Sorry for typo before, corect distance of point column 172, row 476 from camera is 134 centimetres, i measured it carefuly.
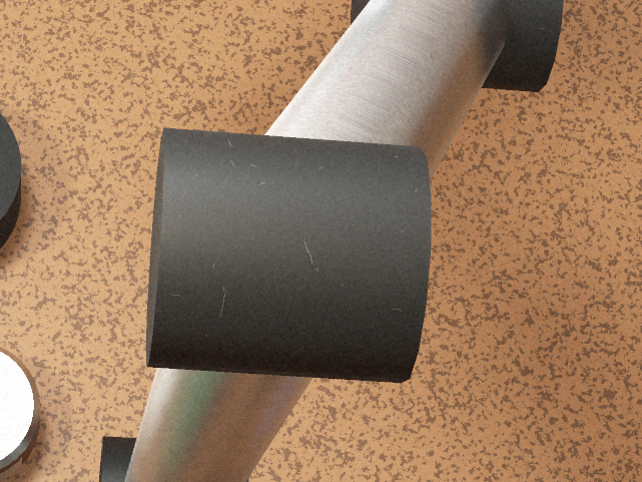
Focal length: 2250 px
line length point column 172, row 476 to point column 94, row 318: 59 centimetres.
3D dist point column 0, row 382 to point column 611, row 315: 54 centimetres.
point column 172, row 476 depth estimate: 134 centimetres.
